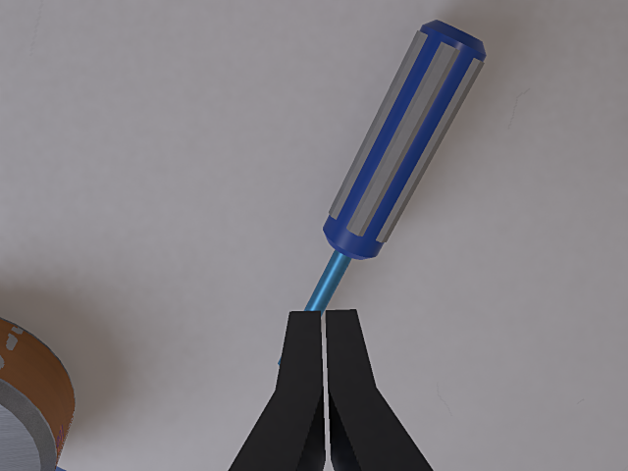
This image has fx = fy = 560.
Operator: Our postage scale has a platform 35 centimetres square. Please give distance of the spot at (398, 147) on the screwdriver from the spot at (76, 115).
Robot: Roughly 10.2 centimetres.
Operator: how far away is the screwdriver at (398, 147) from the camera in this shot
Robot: Roughly 17.1 centimetres.
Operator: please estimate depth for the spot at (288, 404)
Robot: Roughly 10.4 centimetres.
